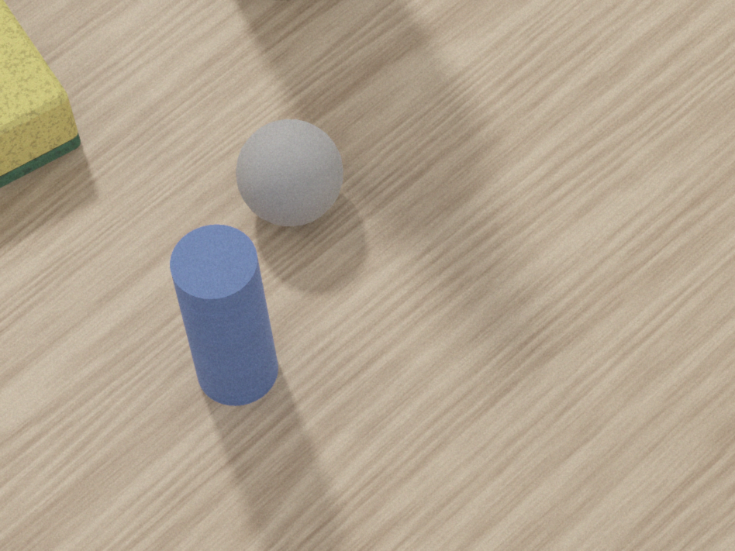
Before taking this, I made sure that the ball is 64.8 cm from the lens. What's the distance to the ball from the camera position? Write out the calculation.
Distance: about 64.8 cm (your figure)
Answer: 64.8 cm
